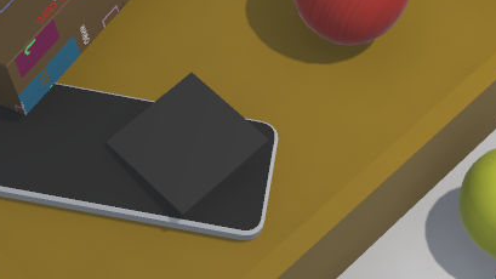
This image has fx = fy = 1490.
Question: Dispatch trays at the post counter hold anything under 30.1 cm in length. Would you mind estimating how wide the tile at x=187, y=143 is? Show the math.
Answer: Distance: about 79.4 cm
Edges: (144, 180), (229, 105)
Span in pixels = sqrt((229 - 144)^2 + (180 - 105)^2) = 113 px
Actual span = distance * span in pixels / focal length = 79.4 * 113 / 1490 = 6.0 cm
